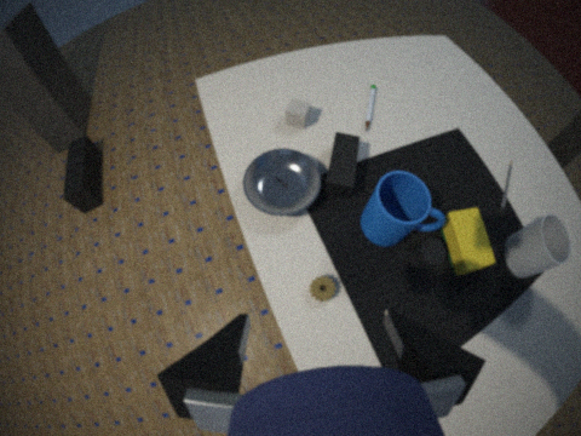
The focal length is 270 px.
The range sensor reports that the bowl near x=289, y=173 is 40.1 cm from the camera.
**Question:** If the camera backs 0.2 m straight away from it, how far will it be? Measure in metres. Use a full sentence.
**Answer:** That comes to 0.601 m.

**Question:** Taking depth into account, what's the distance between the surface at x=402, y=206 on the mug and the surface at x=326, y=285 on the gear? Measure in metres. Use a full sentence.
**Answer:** In the real scene, the surface at x=402, y=206 on the mug and the surface at x=326, y=285 on the gear are separated by 0.155 m, point to point.

